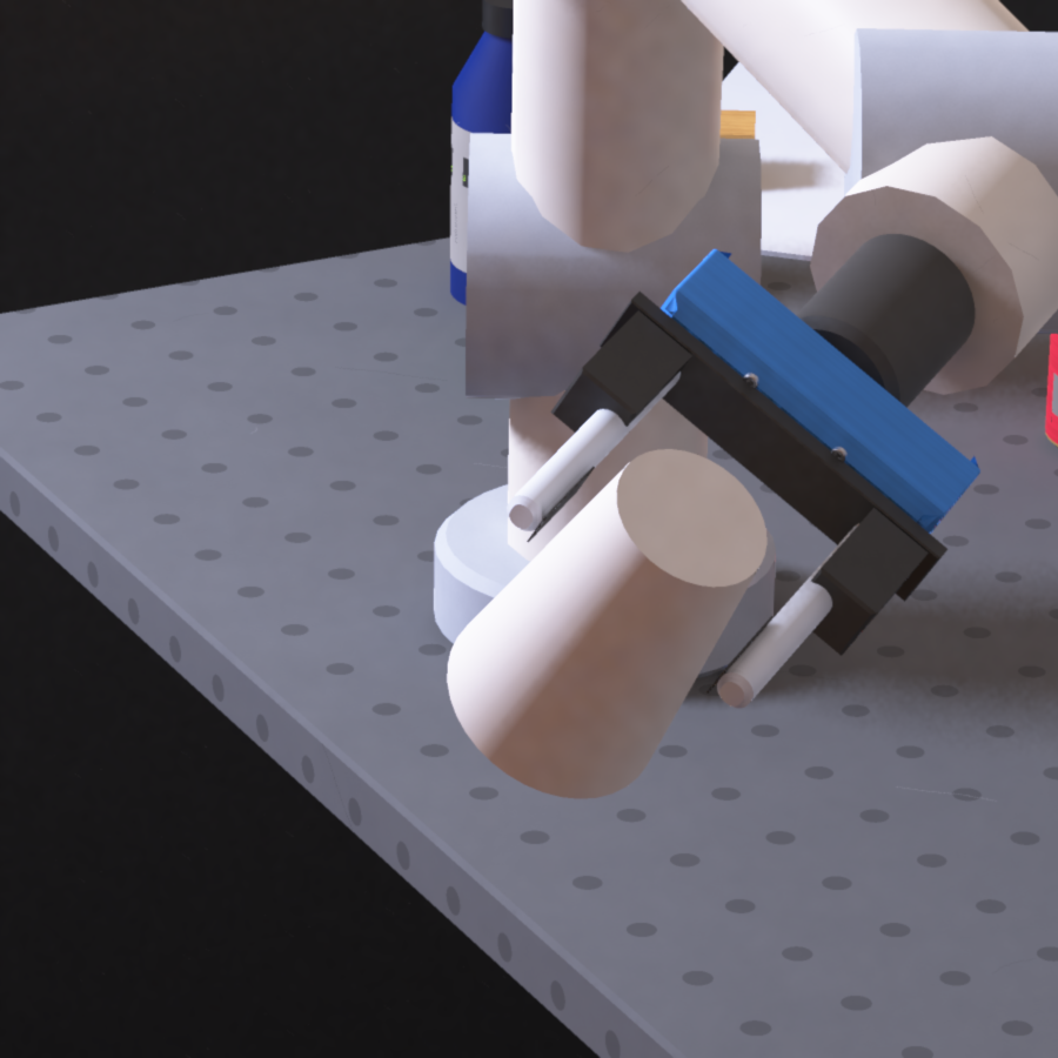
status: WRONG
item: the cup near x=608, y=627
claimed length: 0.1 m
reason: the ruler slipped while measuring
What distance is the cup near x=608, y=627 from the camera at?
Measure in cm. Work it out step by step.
Physical span: about 11.0 cm
Endpoints: (510, 775), (693, 454)
Span in pixels = sqrt((693 - 510)^2 + (775 - 454)^2) = 369 px
Focal length: about 5570 px
Distance = focal length * physical span / span in pixels = 5570 * 11.0 / 369 = 166.0 cm
